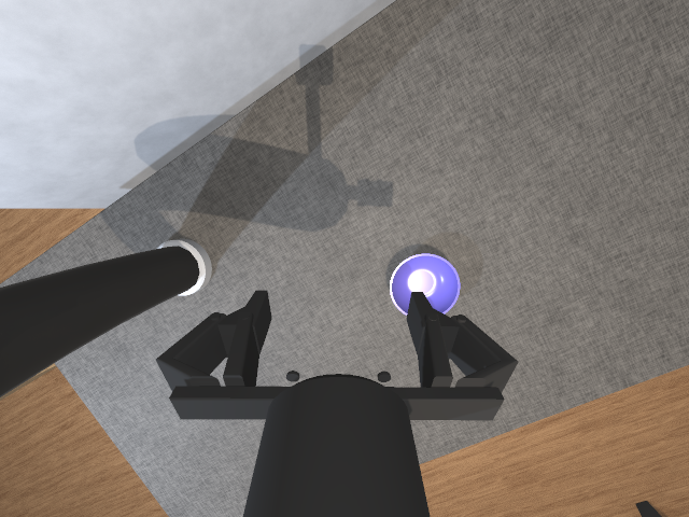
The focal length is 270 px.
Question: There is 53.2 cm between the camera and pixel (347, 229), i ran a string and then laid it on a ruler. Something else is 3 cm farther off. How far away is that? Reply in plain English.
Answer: Going by the figure you gave, it's 56.2 cm.

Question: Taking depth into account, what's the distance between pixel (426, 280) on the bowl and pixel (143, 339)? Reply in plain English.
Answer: 65.5 cm

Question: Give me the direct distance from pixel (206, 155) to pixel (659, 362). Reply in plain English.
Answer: It comes to 97 cm.

